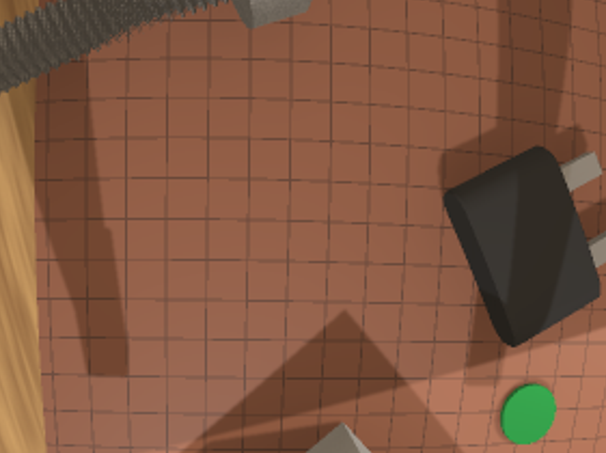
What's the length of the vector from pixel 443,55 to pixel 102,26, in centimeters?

8.5 cm

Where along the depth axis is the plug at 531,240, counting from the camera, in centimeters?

14.4 cm

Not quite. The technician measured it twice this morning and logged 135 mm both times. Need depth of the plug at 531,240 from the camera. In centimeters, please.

13.5 cm

